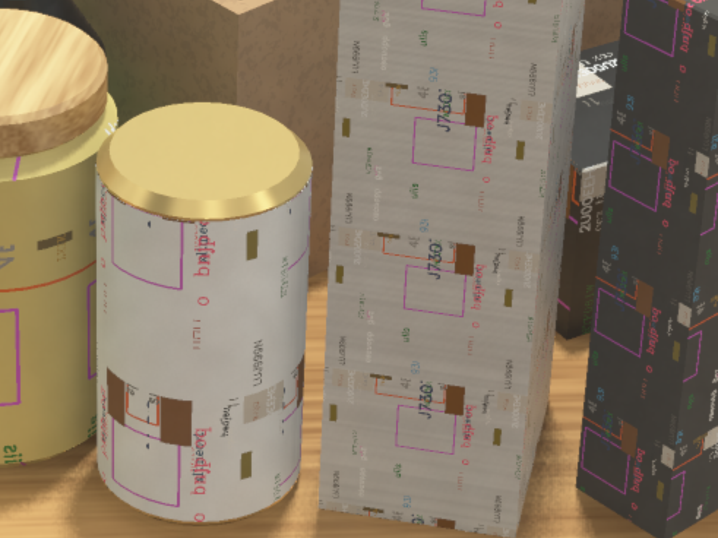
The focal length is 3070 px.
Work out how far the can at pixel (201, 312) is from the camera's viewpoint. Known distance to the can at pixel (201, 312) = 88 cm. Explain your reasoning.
Distance ≈ 88.0 cm (as stated)
No estimate is needed, so the answer is 88.0 cm.
